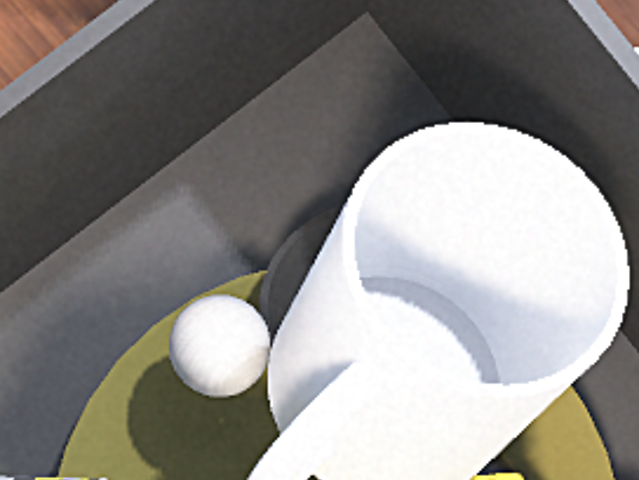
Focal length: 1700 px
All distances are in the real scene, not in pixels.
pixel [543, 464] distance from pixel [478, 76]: 6 inches.
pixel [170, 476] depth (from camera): 25.1 inches.
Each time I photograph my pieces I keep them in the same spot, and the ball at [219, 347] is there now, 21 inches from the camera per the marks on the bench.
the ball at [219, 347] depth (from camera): 21 inches.
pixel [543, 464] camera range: 23.6 inches.
